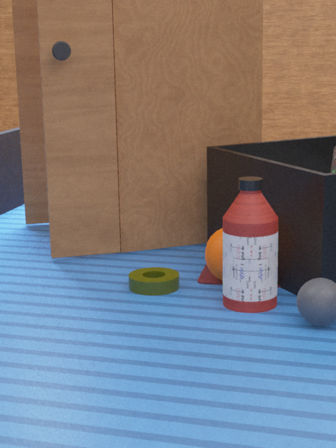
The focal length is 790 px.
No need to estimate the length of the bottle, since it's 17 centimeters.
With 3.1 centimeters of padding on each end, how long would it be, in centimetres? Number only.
23.2

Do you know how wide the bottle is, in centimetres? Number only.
6.8

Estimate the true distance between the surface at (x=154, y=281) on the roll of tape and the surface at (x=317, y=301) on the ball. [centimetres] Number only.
24.1

